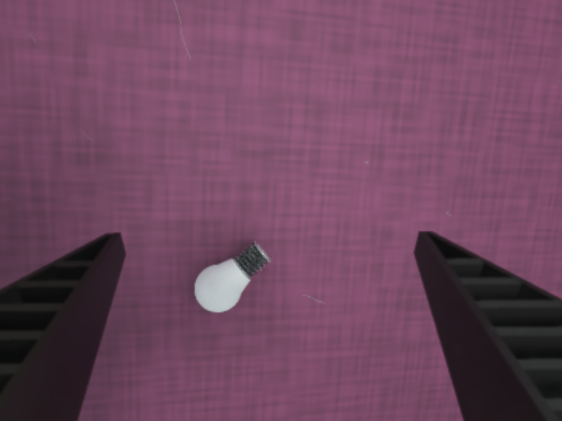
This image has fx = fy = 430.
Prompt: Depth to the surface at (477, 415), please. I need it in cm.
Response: 7.3 centimeters

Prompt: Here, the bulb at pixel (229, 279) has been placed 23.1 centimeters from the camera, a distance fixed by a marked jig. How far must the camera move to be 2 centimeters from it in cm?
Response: 21.1 centimeters

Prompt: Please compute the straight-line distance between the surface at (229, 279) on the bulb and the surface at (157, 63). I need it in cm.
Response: 11.9 centimeters

